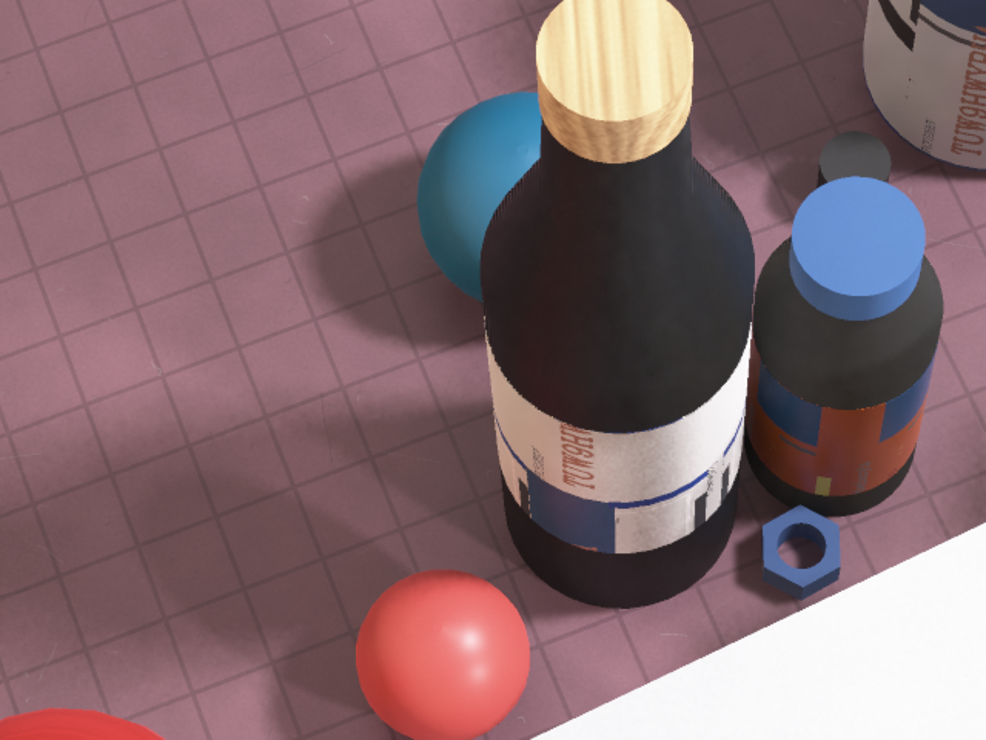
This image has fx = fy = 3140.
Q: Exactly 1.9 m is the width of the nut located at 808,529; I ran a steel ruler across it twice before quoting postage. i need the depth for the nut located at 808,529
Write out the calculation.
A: 1.9 m can't be right, so I'll go by the picture.
Real size: about 1.9 cm
Opposite edges: (761, 552), (838, 552)
Apparent size = 838 - 761 = 77 px
Distance = focal length * real size / apparent size = 3140 * 1.9 / 77 = 77.5 cm
